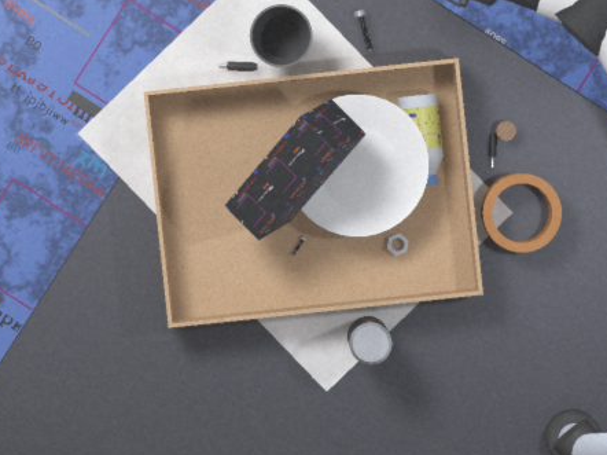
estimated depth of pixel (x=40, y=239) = 15 feet
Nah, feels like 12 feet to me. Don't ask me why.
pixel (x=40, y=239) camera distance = 15 feet
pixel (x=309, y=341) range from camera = 13 feet
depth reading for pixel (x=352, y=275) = 13 feet
